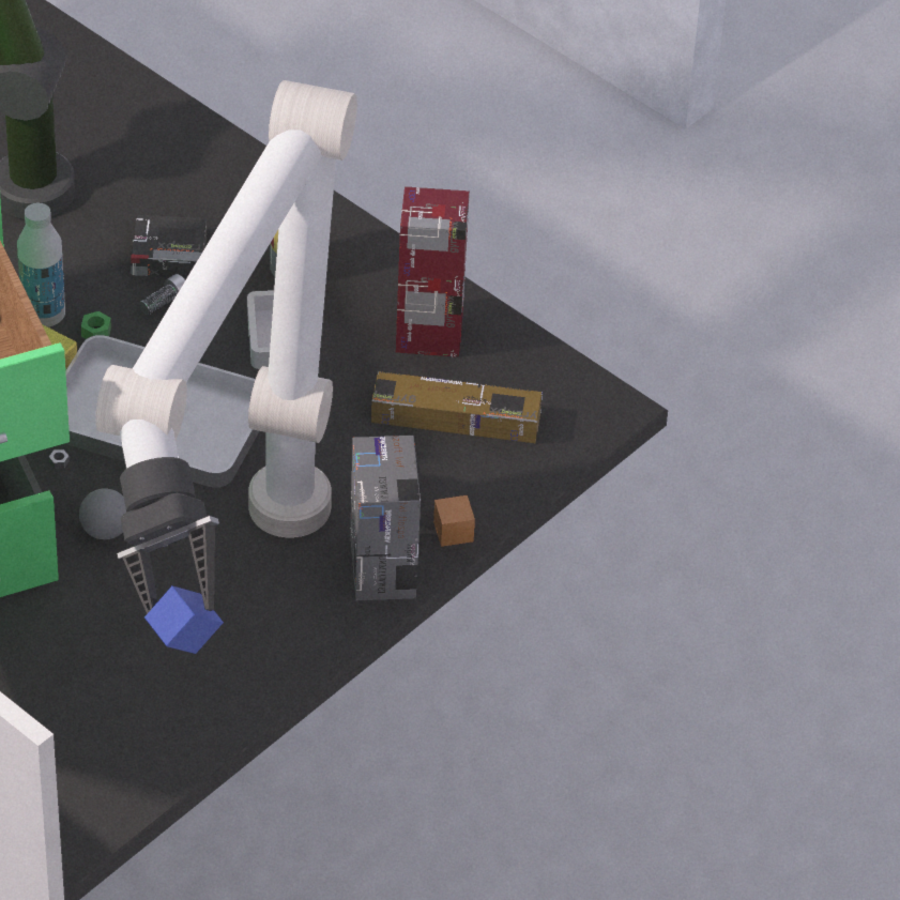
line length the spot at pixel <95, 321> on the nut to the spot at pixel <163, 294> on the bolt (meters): 0.09
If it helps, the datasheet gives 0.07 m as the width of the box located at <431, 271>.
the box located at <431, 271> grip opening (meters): 0.07
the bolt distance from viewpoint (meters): 4.05
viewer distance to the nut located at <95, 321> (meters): 4.04
